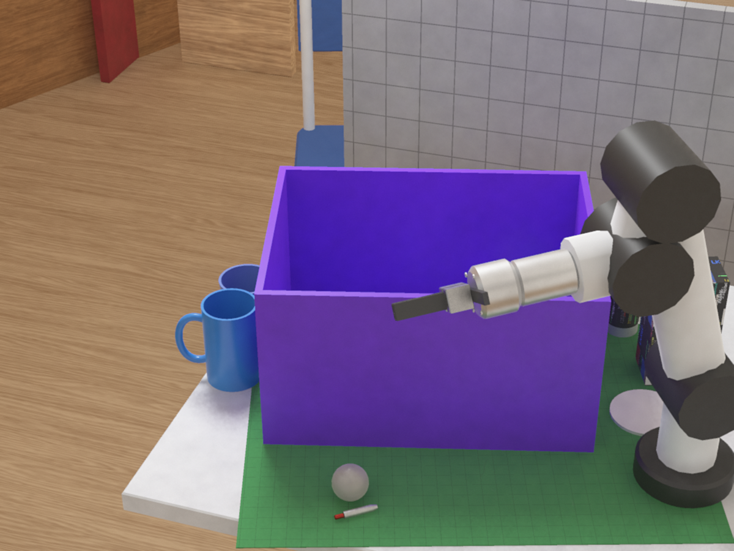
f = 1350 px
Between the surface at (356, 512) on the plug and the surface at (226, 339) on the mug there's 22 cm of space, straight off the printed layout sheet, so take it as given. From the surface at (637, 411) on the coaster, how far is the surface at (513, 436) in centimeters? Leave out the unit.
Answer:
13
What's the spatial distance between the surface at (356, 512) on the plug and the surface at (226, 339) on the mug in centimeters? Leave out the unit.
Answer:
22
